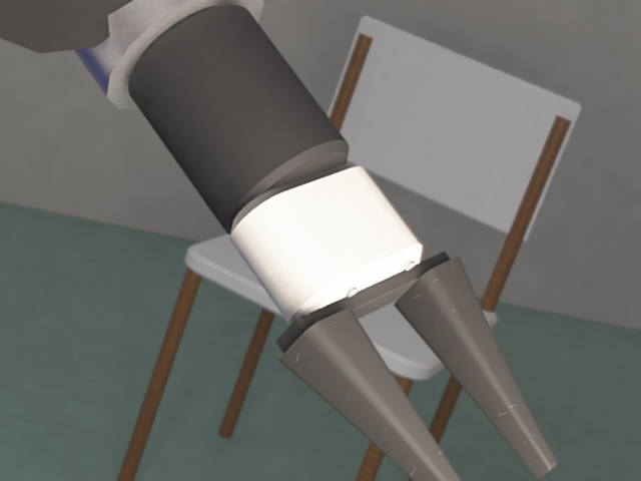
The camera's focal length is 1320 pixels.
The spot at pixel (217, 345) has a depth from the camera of 116.3 in.
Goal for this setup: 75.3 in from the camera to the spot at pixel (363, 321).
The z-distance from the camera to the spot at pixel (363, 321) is 80.4 in.
